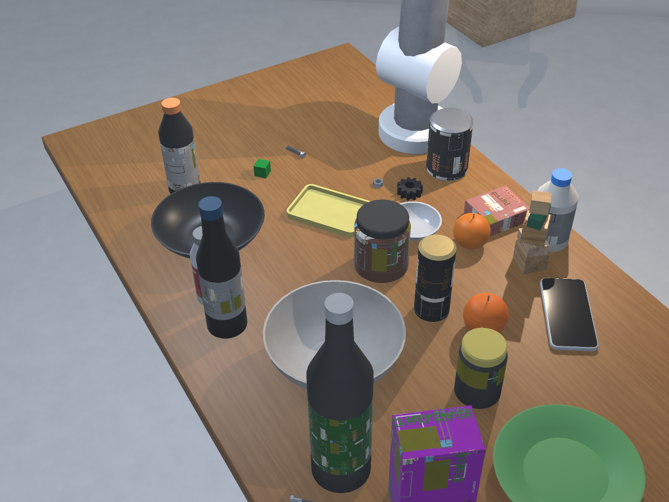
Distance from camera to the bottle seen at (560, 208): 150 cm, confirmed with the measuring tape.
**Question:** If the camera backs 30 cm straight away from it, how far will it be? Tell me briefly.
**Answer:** It works out to 180 cm.

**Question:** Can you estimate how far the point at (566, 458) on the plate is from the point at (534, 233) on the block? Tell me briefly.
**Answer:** It comes to 39.7 cm.

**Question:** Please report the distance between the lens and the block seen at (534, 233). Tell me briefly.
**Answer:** That's 146.9 cm.

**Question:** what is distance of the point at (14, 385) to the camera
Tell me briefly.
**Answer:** That's 233.1 cm.

